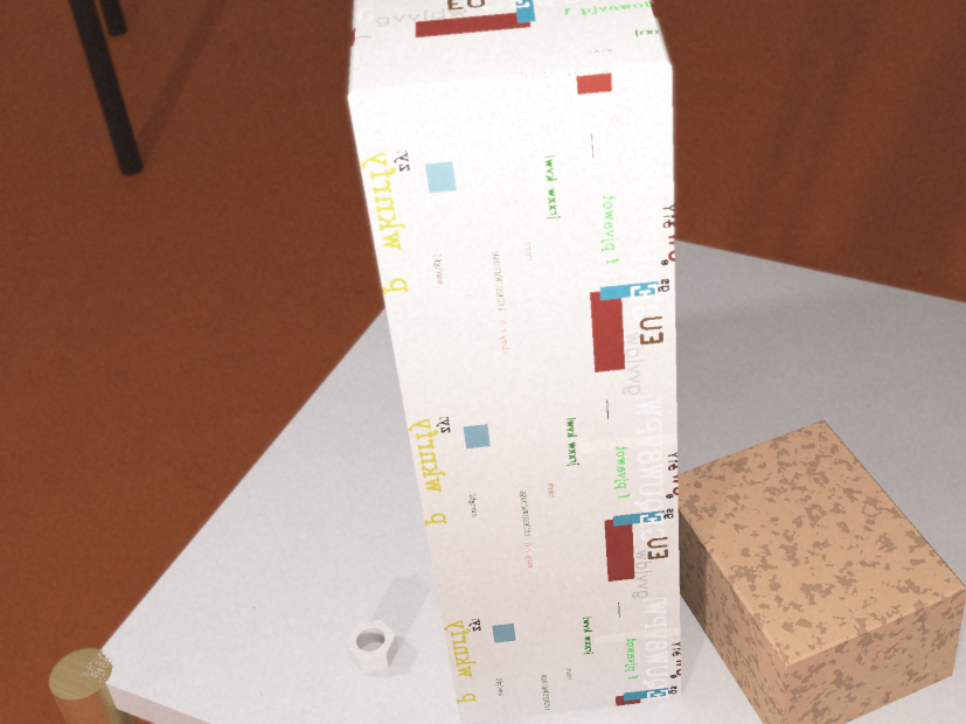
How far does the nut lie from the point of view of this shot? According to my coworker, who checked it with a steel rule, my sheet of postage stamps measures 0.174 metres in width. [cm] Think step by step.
True span ≈ 1.4 cm
Opposite edges: (347, 652), (396, 641)
Span in pixels = √((396 - 347)² + (652 - 641)²) = 50 px
Focal length ≈ 1420 px
Distance from the camera = focal length · true span / span in pixels = 1420 · 1.4 / 50 = 39.8 cm
